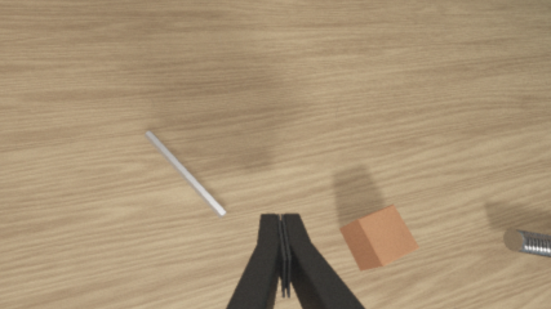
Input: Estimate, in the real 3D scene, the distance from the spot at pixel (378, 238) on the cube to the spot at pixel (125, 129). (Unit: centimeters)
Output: They're about 18.5 cm apart.
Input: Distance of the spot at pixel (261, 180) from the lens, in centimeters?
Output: The camera is 20.9 cm from the spot at pixel (261, 180).
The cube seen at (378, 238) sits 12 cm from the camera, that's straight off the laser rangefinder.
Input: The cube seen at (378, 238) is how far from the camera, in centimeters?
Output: Depth: 12 cm.
